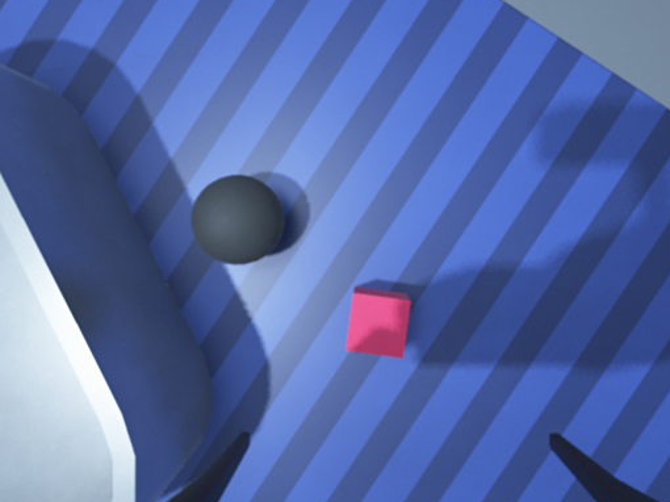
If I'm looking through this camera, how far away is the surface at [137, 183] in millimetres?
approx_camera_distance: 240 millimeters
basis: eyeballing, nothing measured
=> 247
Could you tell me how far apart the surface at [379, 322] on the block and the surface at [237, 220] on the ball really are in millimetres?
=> 79
